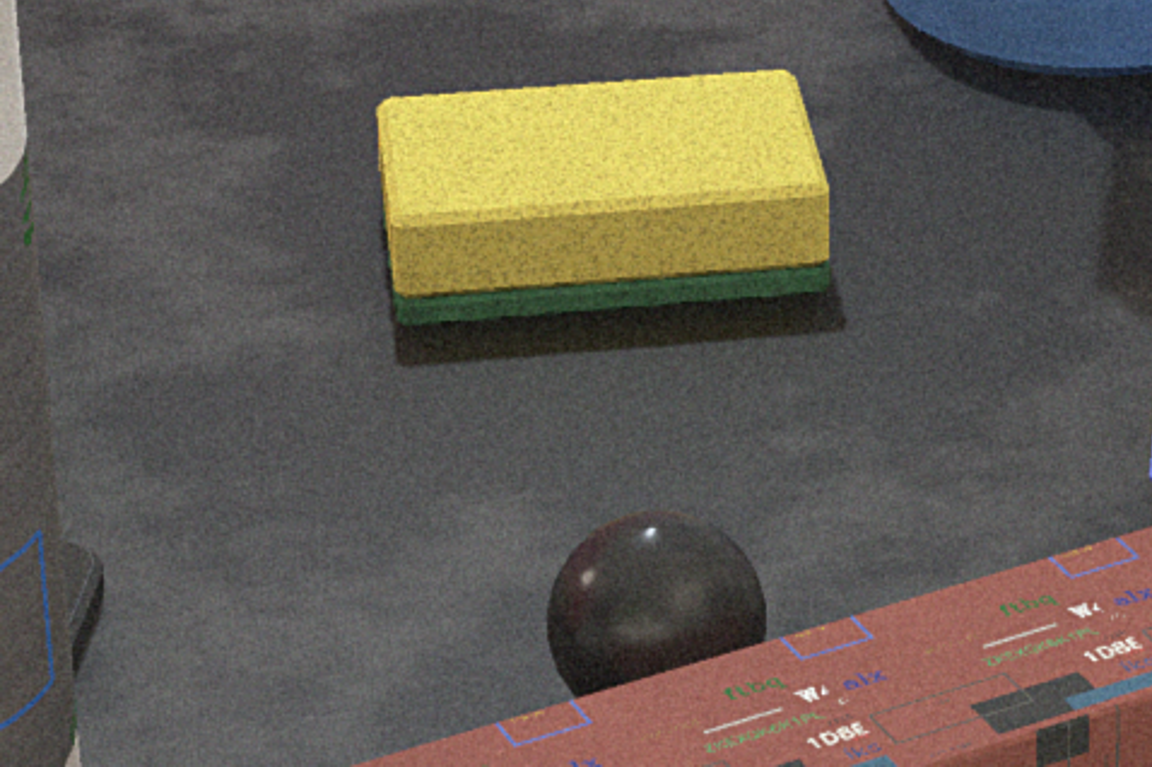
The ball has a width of 0.038 metres.
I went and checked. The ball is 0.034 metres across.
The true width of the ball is 0.034 metres.
